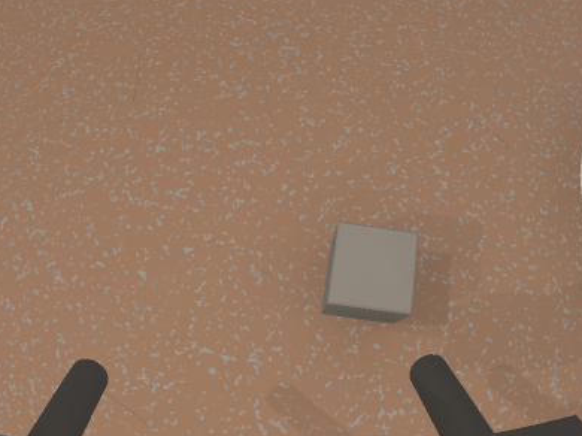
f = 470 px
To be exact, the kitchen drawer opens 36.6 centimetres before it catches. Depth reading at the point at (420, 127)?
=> Approx. 19.4 centimetres
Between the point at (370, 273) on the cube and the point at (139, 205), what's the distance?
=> Approx. 9.5 centimetres
